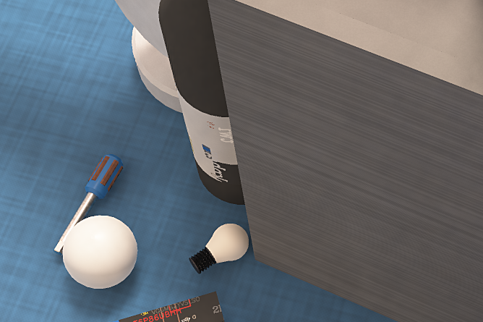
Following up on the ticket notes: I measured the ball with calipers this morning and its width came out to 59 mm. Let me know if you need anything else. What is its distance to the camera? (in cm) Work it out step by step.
True size = 5.9 cm (from the question)
Endpoints: (63, 252), (137, 252)
Size in the image = 137 - 63 = 74 px
Focal length ≈ 1070 px
Depth = focal length * true size / size in the image = 1070 * 5.9 / 74 = 85.3 cm
